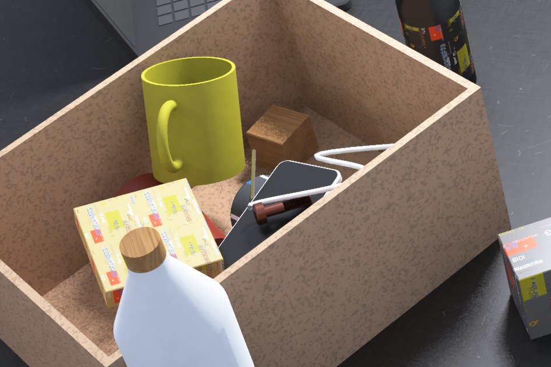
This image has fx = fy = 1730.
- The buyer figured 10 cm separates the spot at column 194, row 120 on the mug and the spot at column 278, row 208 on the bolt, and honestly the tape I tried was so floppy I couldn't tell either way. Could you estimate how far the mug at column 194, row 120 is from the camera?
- Roughly 157 cm.
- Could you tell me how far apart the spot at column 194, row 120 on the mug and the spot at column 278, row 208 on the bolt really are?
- Roughly 13 cm.
